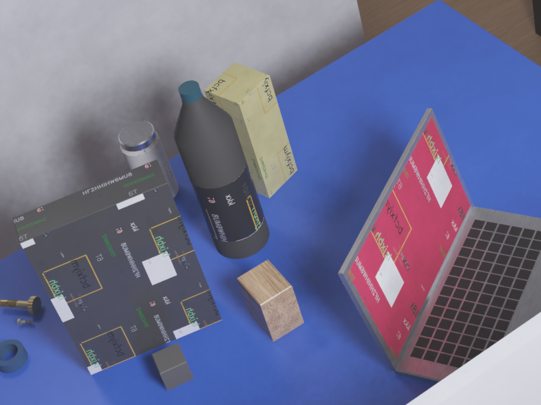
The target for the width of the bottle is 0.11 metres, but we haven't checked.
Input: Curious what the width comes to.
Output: about 0.09 metres
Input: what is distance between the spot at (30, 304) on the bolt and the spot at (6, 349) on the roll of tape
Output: about 0.08 metres
